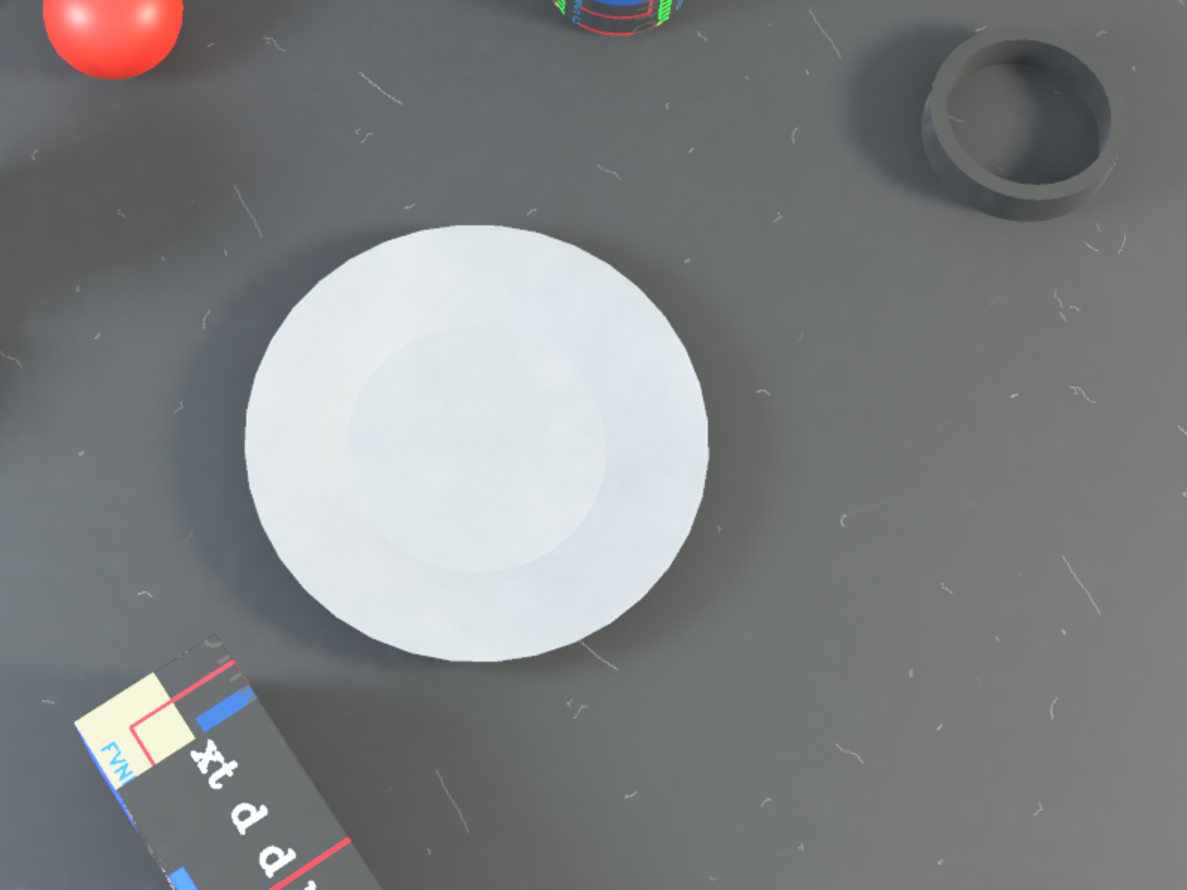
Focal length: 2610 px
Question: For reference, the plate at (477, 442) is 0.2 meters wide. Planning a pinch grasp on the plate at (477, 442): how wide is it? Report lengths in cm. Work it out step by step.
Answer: True size = 20.0 cm, as given
No estimate is needed, so the answer is 20.0 cm.
